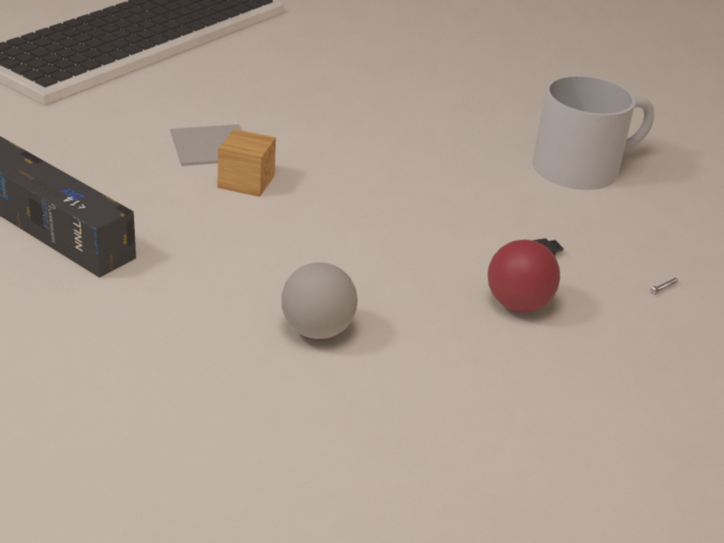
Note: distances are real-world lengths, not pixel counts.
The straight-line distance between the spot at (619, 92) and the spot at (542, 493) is 18.8 inches.
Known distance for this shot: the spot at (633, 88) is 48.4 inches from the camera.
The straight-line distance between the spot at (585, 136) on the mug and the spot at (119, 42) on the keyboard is 20.3 inches.
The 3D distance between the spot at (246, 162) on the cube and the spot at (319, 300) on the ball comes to 8.8 inches.
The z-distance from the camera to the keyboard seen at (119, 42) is 46.5 inches.
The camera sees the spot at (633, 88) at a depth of 48.4 inches.
